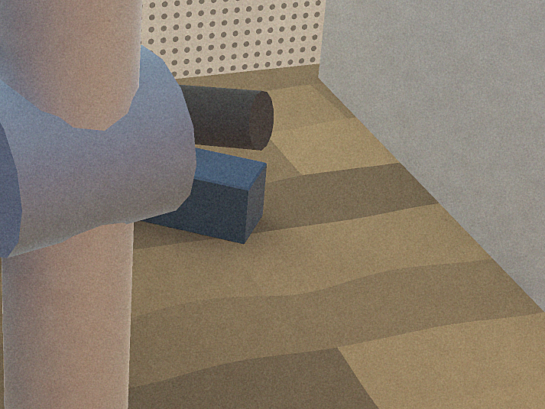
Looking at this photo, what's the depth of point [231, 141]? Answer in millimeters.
535 millimeters
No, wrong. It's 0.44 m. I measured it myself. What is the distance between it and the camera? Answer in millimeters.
440 millimeters
